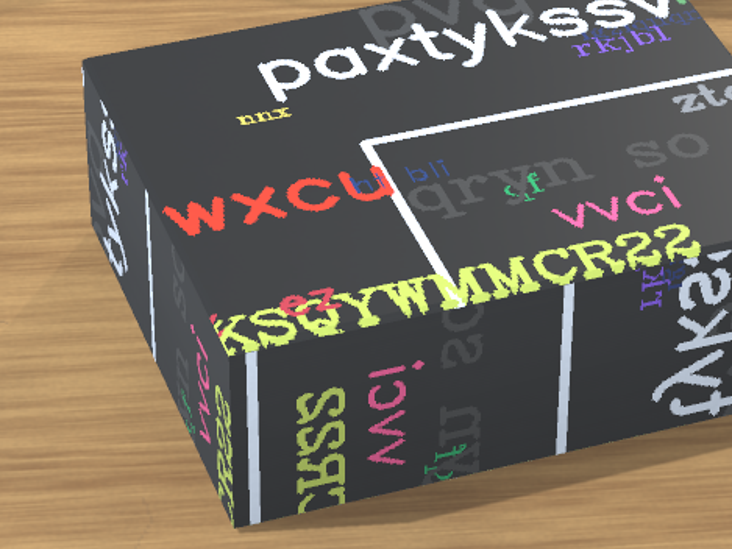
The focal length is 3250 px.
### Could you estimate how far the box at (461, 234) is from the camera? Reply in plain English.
Estimated at 41.4 cm.

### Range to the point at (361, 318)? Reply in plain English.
About 40 cm from the camera.

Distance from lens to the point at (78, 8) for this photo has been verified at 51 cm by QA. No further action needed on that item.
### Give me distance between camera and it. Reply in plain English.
51 cm from the camera.

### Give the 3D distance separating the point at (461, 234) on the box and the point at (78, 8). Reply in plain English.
11.8 cm

